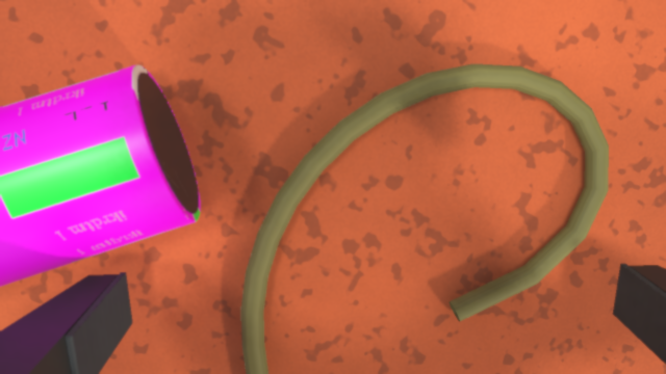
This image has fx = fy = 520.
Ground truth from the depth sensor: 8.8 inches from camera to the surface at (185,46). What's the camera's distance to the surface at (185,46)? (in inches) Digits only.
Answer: 8.8
